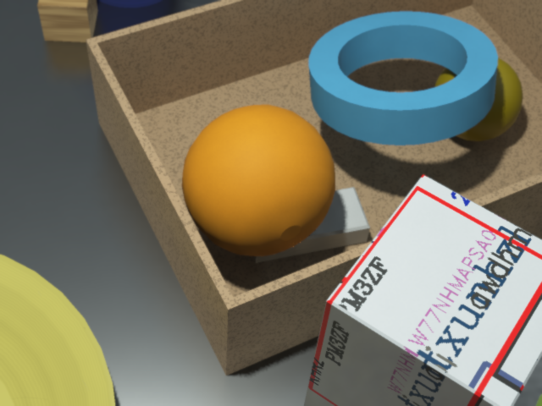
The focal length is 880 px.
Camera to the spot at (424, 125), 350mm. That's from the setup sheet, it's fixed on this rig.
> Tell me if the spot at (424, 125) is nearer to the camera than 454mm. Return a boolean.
True
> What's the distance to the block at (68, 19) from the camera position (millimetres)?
437mm
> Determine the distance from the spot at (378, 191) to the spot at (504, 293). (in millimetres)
193mm
